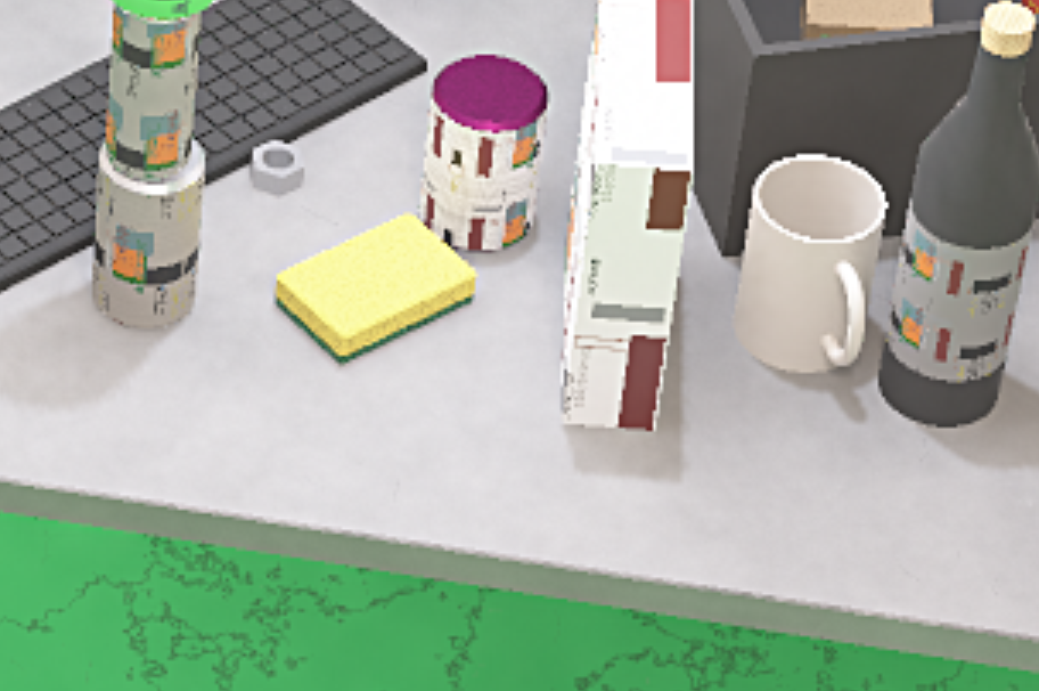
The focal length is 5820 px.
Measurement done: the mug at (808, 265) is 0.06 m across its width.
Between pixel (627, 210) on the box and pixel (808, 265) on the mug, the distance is 0.13 m.
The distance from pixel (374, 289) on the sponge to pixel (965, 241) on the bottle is 0.29 m.
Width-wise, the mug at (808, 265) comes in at 0.06 m.
